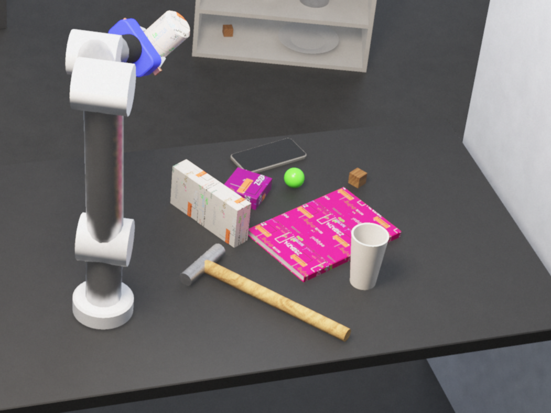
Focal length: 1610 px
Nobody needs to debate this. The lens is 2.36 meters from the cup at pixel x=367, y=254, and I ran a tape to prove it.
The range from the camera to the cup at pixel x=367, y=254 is 2.36 meters.
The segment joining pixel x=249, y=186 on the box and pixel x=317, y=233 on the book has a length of 0.14 meters.
